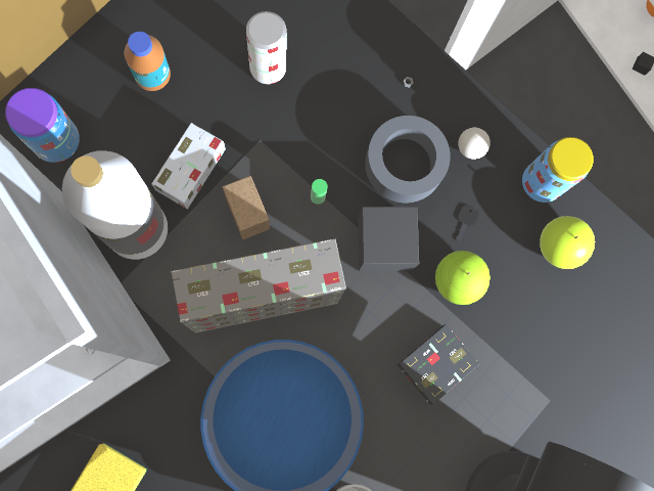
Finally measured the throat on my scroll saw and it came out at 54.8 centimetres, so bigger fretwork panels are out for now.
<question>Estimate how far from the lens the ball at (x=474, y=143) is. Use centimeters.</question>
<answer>119.1 centimetres</answer>
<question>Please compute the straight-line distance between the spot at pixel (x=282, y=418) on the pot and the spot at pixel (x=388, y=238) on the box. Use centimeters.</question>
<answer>28.3 centimetres</answer>
